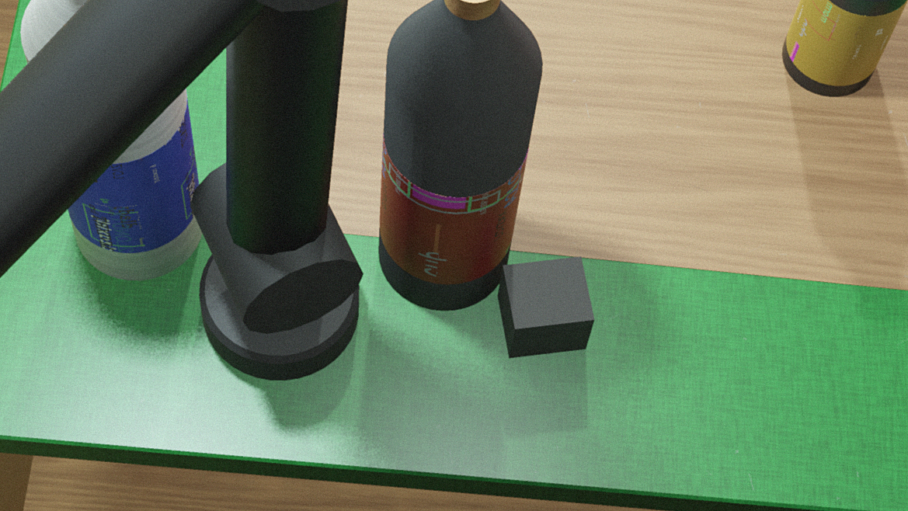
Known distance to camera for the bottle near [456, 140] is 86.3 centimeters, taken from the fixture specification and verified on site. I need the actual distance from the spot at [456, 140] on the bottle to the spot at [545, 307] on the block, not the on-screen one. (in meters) 0.162 m
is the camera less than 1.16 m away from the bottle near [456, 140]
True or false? true
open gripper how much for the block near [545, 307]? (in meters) 0.05 m
